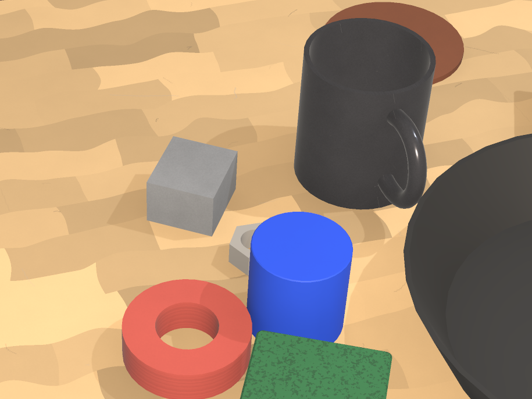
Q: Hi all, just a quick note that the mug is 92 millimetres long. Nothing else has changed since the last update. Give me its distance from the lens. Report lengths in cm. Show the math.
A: True size ≈ 9.2 cm (as stated)
Endpoints: (357, 209), (372, 19)
Size in the image = sqrt((372 - 357)^2 + (209 - 19)^2) = 191 px
Focal length ≈ 1340 px
Distance = focal length * true size / size in the image = 1340 * 9.2 / 191 = 64.5 cm
